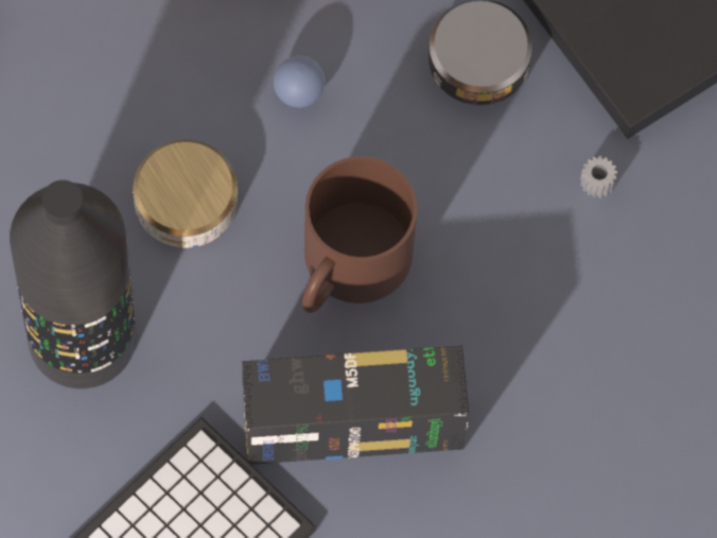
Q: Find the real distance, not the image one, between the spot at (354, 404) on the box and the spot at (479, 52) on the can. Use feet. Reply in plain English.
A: Straight-line distance, the spot at (354, 404) on the box to the spot at (479, 52) on the can: 1.1 ft.
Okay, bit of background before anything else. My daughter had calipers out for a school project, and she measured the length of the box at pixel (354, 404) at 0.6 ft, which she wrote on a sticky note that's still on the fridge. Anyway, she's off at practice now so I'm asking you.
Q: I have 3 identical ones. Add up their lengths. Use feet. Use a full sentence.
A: That would be 1.8 ft.
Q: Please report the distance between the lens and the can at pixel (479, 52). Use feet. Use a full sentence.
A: The depth at the can at pixel (479, 52) is 10.9 ft.
